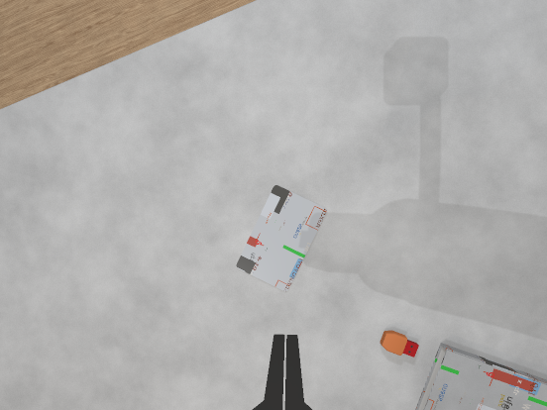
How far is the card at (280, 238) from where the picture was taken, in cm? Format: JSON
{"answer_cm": 24.6}
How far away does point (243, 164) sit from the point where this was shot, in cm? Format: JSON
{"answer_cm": 25.1}
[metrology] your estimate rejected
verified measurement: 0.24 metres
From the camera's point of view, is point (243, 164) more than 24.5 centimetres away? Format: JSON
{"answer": false}
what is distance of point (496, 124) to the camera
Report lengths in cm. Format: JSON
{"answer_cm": 22.1}
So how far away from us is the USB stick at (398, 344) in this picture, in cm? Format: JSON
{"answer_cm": 21.7}
